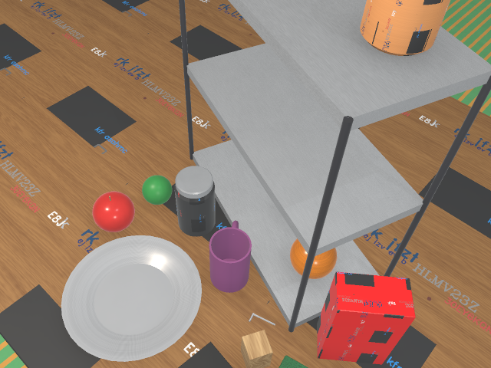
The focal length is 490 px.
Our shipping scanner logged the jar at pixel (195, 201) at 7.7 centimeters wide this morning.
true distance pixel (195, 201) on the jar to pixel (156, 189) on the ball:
14.3 centimeters
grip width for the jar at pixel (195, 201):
7.7 centimeters
